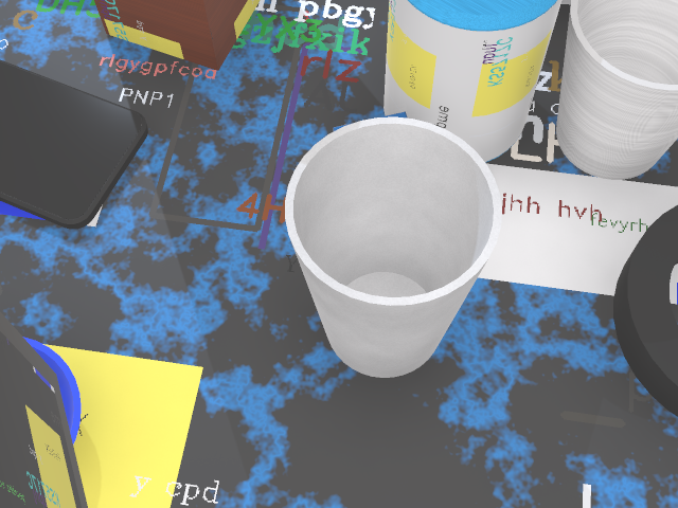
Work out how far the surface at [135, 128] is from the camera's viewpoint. 45.6 centimeters
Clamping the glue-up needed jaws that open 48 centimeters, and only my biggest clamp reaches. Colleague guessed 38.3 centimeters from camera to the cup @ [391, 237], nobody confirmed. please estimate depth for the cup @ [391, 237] 39.8 centimeters
